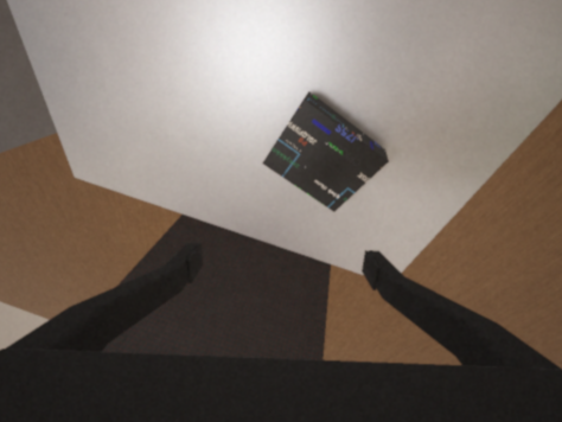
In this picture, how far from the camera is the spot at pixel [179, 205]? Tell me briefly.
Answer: Depth: 36.7 centimetres.
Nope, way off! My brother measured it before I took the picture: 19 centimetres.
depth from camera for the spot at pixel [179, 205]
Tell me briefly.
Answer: 19 centimetres from the camera.
